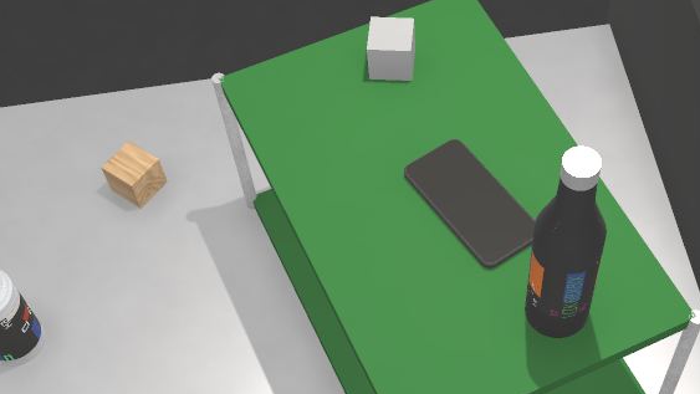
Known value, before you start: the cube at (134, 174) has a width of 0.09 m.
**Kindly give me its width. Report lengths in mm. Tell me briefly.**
90 mm

